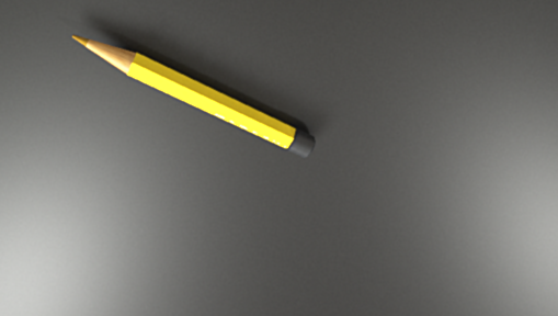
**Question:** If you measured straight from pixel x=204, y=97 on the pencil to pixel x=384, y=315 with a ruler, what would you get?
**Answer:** 0.169 m.

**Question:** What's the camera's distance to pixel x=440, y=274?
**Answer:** 0.313 m.

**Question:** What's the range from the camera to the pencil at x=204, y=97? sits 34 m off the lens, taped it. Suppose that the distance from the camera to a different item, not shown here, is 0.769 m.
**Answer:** 34 m can't be right. It looks like about 0.243 m.

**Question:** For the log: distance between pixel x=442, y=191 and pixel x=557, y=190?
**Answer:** 0.058 m.

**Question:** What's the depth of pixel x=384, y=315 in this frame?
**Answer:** 0.328 m.

